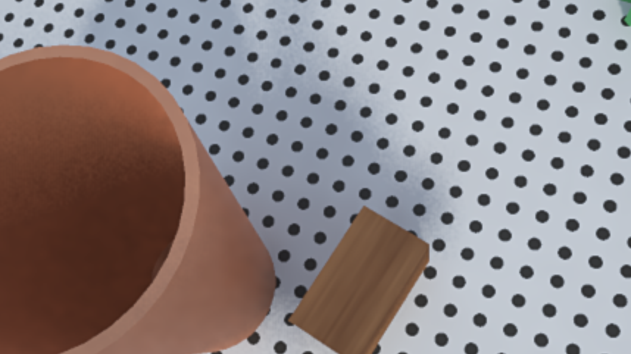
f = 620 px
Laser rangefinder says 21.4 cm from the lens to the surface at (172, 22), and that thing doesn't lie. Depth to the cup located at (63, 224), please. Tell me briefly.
14.5 cm from the camera.
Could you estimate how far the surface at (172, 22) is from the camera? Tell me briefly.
It's 21.4 cm away.
